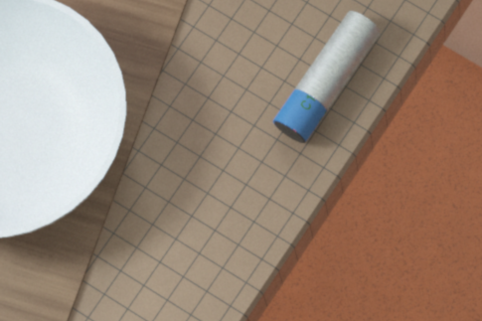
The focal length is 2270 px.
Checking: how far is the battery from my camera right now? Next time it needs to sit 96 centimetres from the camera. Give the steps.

Real size: about 6.7 cm
Endpoints: (287, 134), (367, 18)
Size in pixels = sqrt((367 - 287)^2 + (134 - 18)^2) = 141 px
Depth = focal length * real size / size in pixels = 2270 * 6.7 / 141 = 107.9 cm
